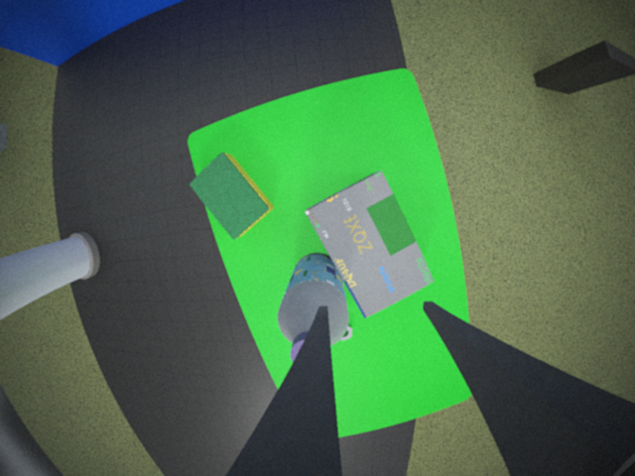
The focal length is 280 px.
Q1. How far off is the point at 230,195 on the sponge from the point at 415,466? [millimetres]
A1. Approx. 2012 mm.

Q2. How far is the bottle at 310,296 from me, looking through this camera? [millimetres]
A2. Approx. 247 mm.

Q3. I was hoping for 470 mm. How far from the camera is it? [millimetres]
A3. Approx. 247 mm.

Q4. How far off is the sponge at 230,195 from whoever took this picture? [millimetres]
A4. Approx. 348 mm.

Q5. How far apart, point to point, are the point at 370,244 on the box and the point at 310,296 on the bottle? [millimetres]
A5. Approx. 116 mm.

